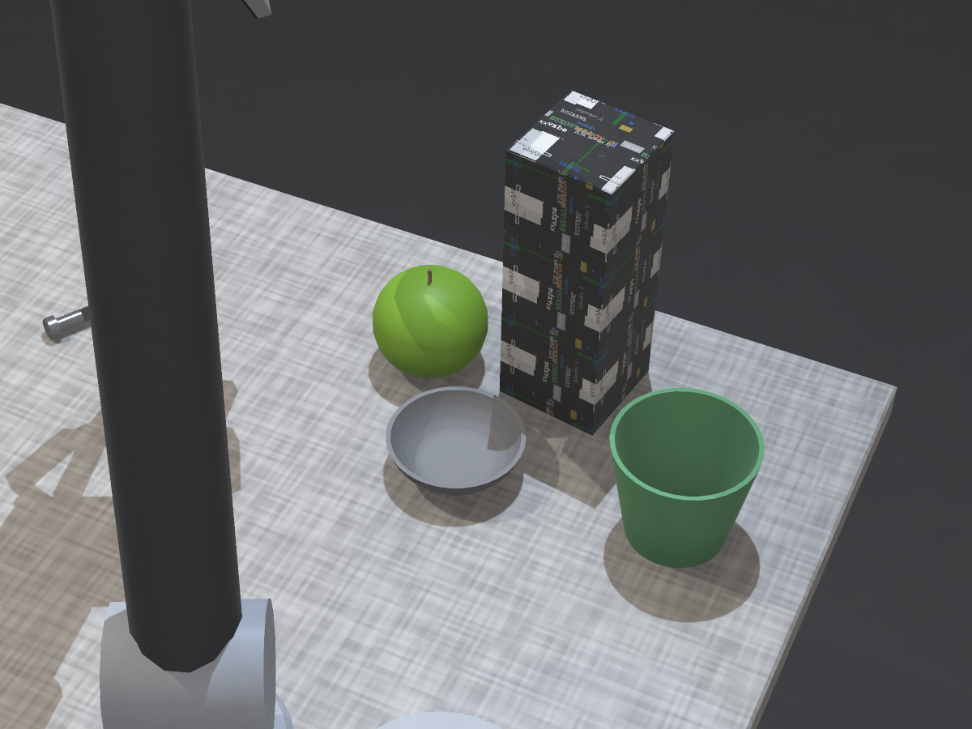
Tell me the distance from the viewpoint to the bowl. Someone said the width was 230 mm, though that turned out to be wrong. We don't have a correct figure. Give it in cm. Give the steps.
Physical size ≈ 8.7 cm
Edges: (385, 440), (525, 440)
Apparent size = 525 − 385 = 140 px
Focal length ≈ 1790 px
Distance from the camera = focal length × physical size / apparent size = 1790 × 8.7 / 140 = 111.2 cm
